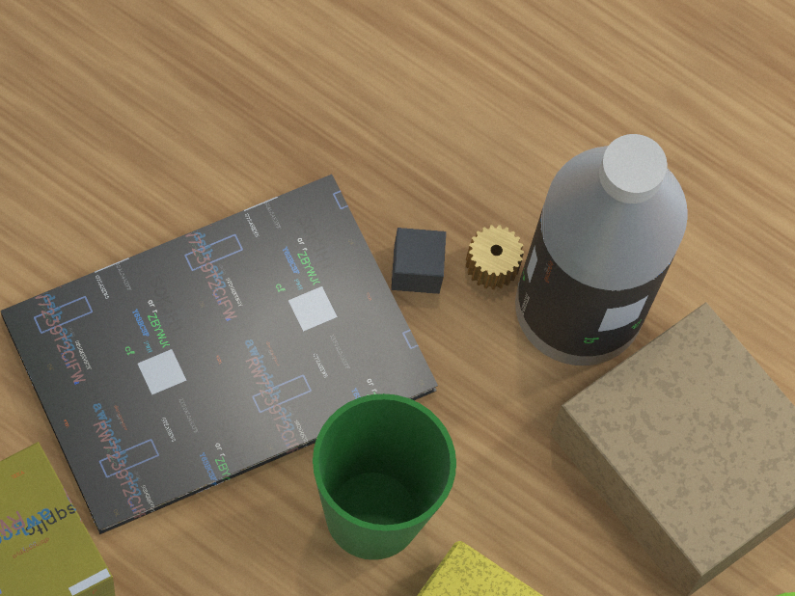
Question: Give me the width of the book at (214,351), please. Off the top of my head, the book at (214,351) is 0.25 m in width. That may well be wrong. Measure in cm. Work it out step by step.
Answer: Depth ≈ 136.8 cm
Endpoints: (172, 240), (267, 462)
Size in the image = √((267 - 172)² + (462 - 240)²) = 241 px
Focal length ≈ 2580 px
Physical size = depth · size in the image / focal length = 136.8 · 241 / 2580 = 12.8 cm
